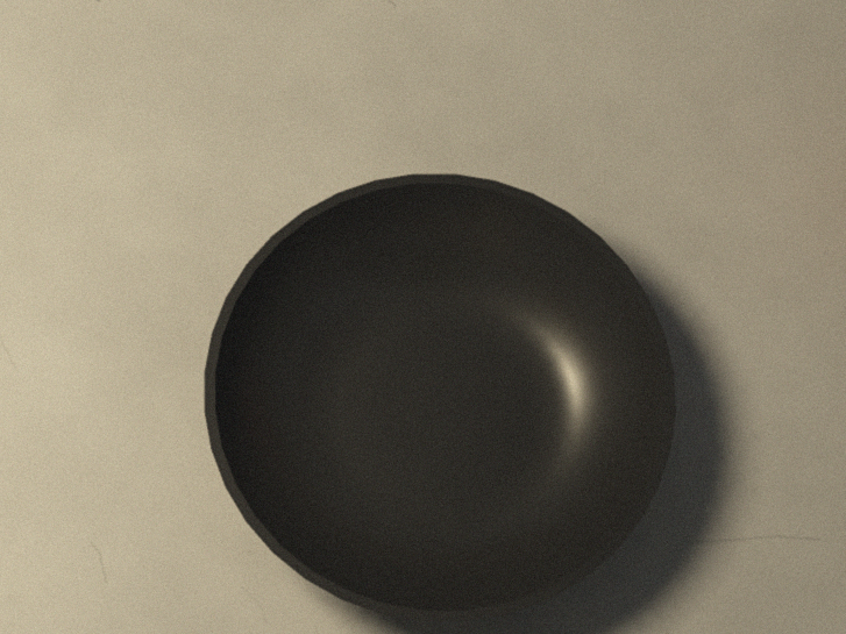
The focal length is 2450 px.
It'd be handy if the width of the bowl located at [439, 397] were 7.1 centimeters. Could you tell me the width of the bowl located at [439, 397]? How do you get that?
Depth ~ 67.1 cm
Edges: (204, 397), (674, 397)
Apparent span = 674 - 204 = 470 px
Physical span = depth * apparent span / focal length = 67.1 * 470 / 2450 = 12.9 cm
